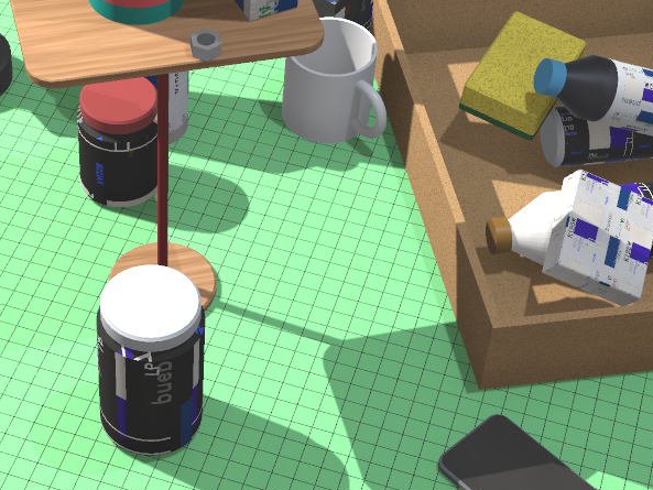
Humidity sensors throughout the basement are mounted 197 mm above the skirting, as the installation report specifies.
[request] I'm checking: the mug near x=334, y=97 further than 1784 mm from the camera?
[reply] No
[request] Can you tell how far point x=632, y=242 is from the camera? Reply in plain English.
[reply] Roughly 1336 mm.
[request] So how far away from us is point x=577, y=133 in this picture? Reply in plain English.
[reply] 1458 mm, roughly.
